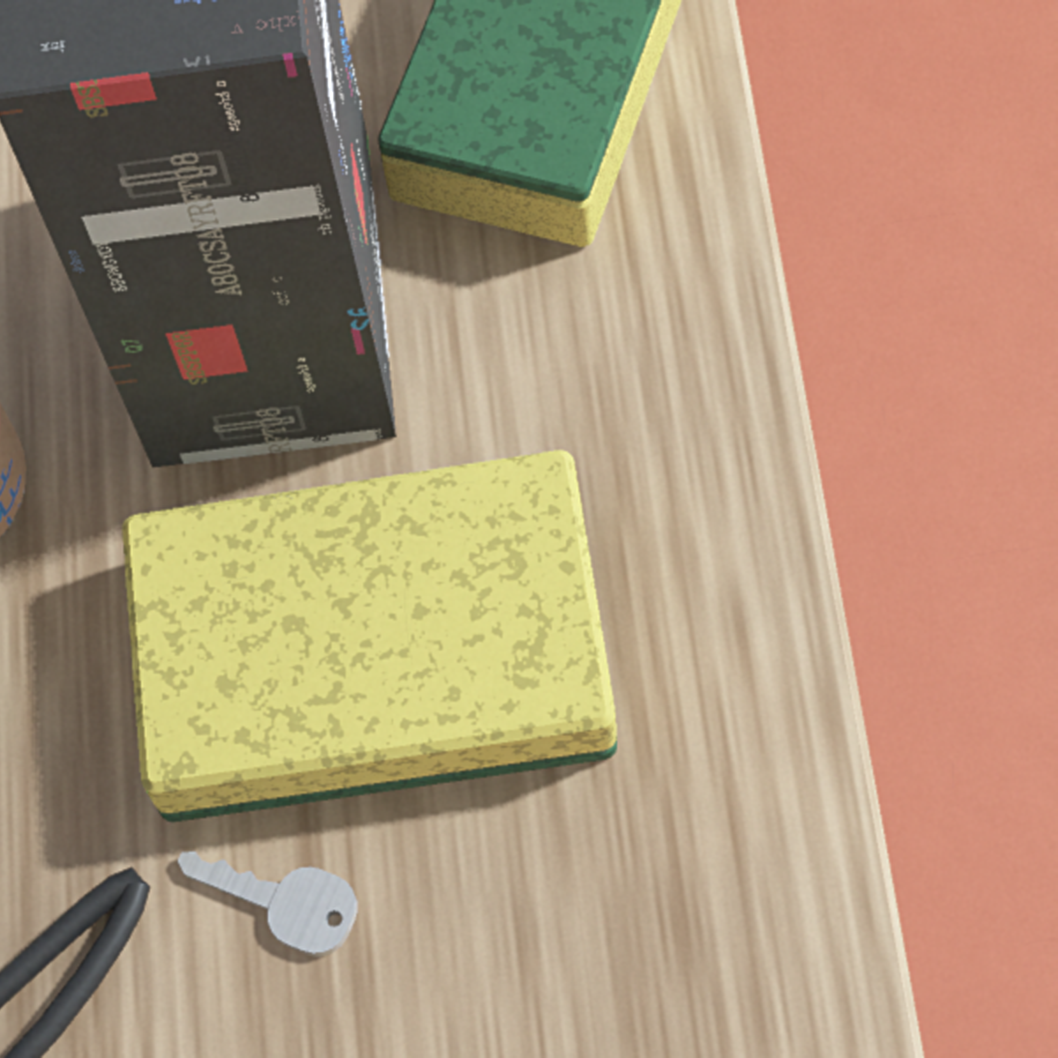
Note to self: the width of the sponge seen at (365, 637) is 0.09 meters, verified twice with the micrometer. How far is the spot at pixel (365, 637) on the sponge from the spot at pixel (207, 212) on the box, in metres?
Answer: 0.14
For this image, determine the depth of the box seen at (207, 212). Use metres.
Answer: 0.65
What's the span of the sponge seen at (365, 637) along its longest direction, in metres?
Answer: 0.13
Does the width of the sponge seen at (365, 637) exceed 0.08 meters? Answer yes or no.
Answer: Yes
